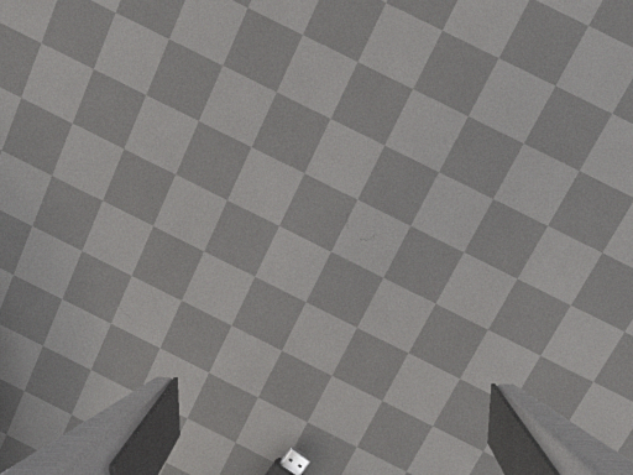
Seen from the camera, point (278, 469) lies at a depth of 6.3 inches.
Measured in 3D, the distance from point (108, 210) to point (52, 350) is 2.1 inches.
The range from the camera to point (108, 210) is 6.2 inches.
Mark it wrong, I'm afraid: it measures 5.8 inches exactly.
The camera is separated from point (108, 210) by 5.8 inches.
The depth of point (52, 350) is 6.1 inches.
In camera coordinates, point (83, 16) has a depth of 5.5 inches.
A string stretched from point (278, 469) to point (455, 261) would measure 3.3 inches.
